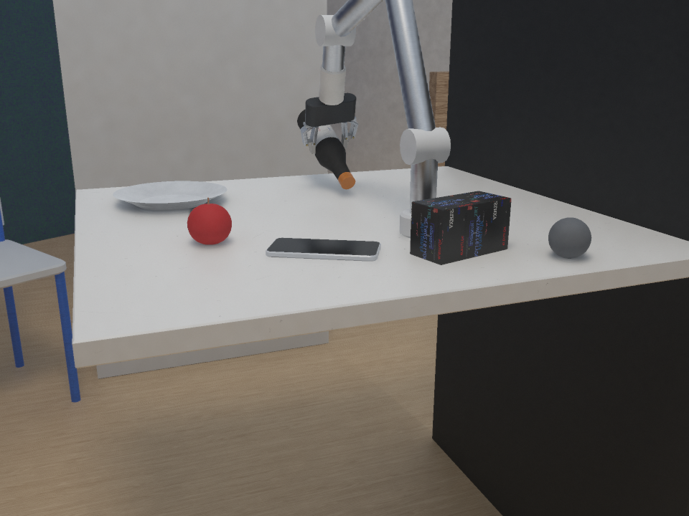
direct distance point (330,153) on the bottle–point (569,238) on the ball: 57.8 cm.
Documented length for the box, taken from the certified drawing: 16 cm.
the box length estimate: 16 cm.
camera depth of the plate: 144.5 cm.
